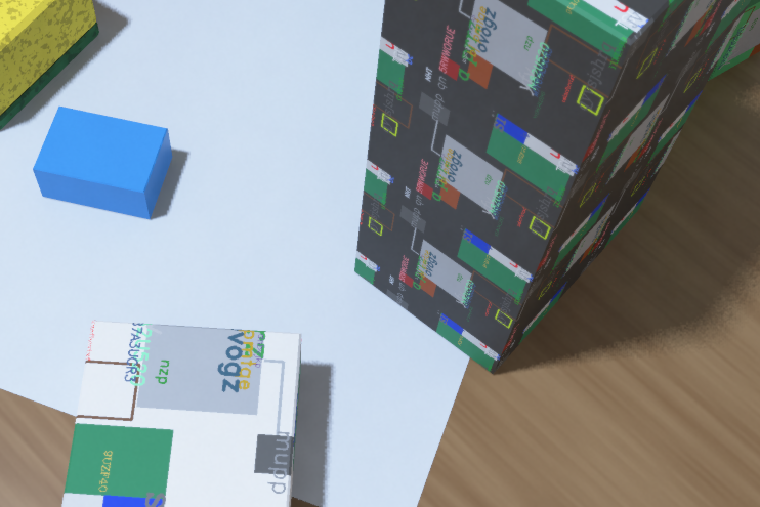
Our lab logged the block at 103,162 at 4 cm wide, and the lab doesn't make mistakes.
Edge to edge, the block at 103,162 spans 4 cm.
